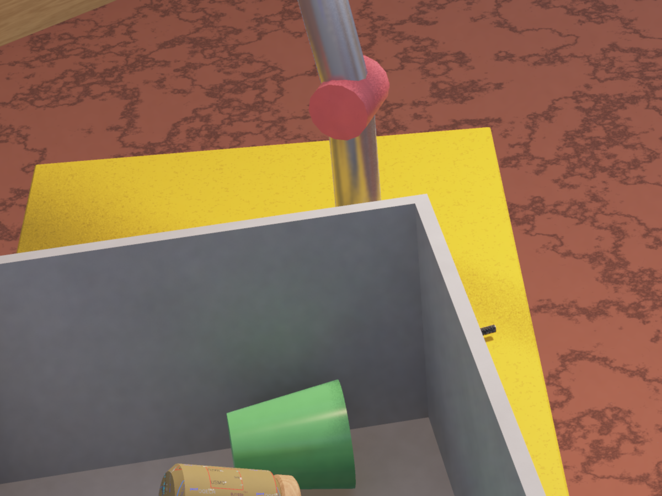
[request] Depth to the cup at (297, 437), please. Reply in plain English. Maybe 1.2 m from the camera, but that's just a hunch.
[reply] Close to 1.5 m.
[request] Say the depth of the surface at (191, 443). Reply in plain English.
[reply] That's 1.6 m.
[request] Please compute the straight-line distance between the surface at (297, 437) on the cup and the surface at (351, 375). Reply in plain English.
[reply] It's about 0.11 m.
